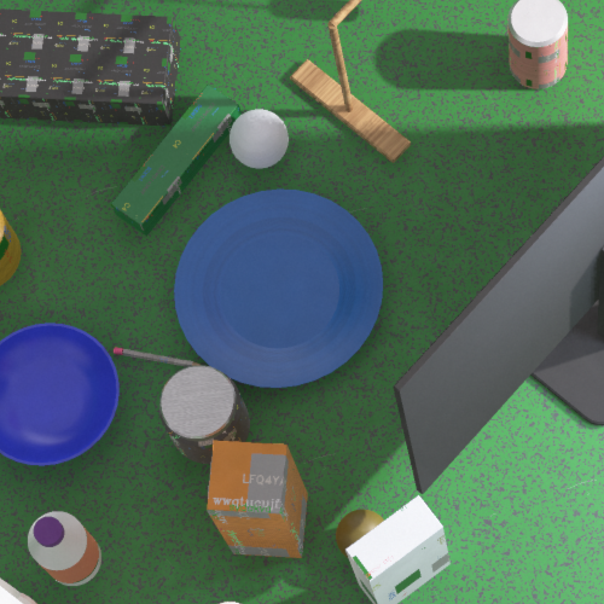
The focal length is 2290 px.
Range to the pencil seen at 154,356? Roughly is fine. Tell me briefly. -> Roughly 2.6 m.
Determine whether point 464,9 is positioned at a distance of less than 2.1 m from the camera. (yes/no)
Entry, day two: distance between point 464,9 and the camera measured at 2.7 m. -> No.
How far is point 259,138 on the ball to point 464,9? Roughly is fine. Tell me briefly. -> I get 0.3 m.
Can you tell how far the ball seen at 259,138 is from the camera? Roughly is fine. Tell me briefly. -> 2.6 m from the camera.
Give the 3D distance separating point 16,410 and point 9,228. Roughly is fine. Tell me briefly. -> It comes to 0.2 m.
